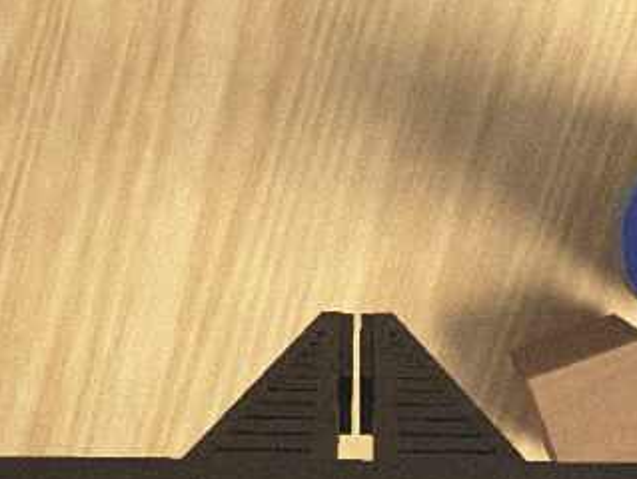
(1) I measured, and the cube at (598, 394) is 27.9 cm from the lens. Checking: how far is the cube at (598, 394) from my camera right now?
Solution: 27.9 cm
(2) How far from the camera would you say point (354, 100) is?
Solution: approximately 32.8 cm
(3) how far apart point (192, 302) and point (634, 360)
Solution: approximately 18.4 cm
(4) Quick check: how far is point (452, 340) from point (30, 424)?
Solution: approximately 19.3 cm
